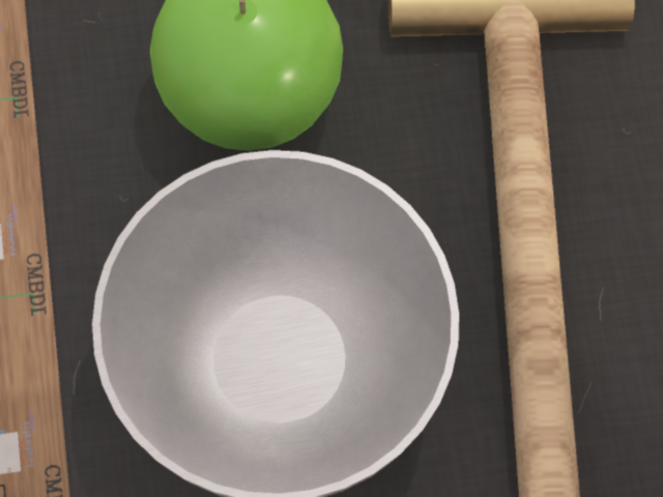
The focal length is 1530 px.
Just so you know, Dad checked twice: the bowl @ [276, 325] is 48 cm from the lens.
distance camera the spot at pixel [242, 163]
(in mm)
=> 455 mm.
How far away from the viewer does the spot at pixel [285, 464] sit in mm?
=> 458 mm.
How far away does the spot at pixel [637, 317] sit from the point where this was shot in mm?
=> 485 mm.
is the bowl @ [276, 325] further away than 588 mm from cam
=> No.
